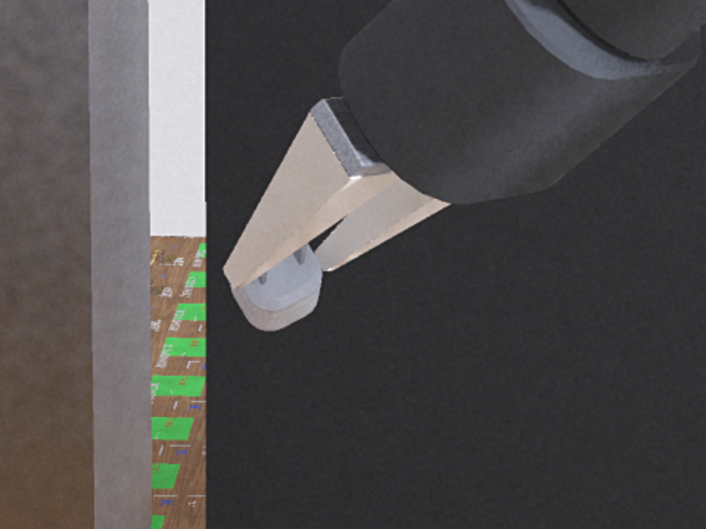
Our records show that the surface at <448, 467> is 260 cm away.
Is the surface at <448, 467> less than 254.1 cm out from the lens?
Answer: no
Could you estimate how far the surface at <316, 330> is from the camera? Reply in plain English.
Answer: That's 257.2 cm.
